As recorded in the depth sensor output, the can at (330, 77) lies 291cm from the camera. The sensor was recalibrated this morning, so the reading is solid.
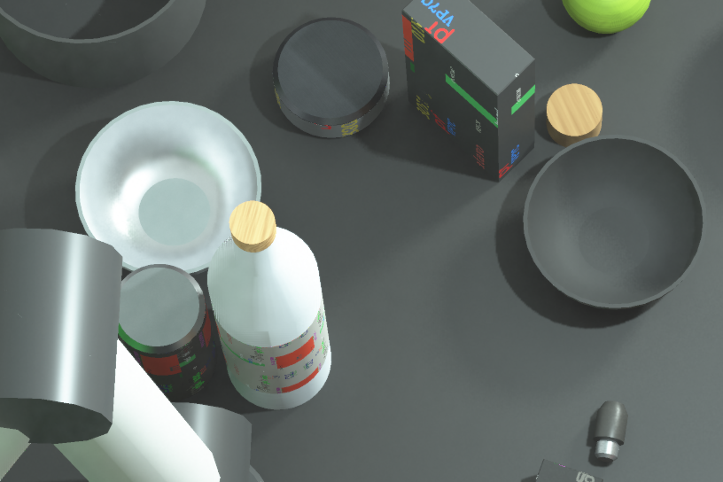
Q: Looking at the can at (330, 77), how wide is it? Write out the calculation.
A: Distance from the camera = 291.0 cm (given)
Edges: (274, 82), (388, 72)
Size in the image = sqrt((388 - 274)**2 + (82 - 72)**2) = 114 px
Focal length ~ 4000 px
Physical size = distance from the camera * size in the image / focal length = 291.0 * 114 / 4000 = 8.3 cm
